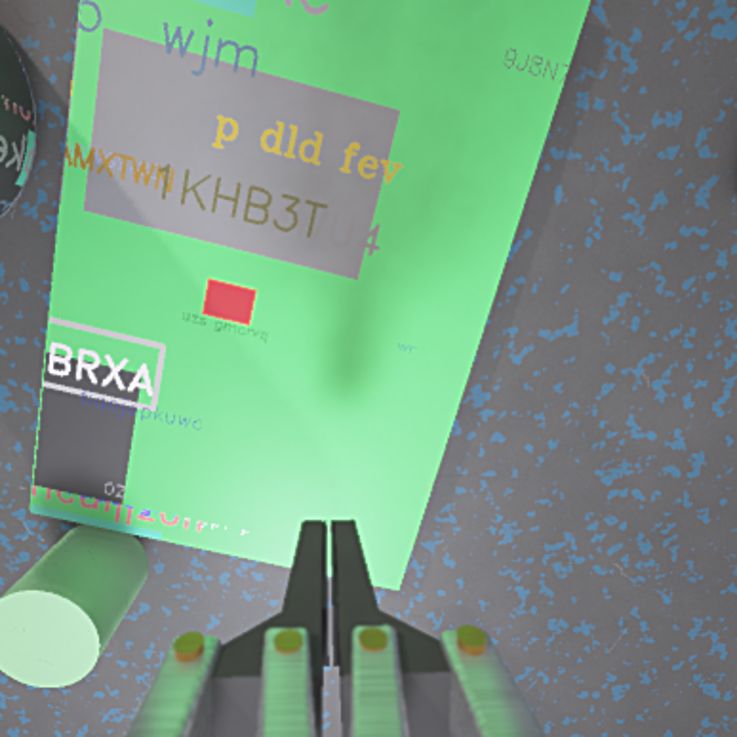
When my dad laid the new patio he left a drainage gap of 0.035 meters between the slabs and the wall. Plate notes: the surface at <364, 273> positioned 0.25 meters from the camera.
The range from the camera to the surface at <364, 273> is 0.25 meters.
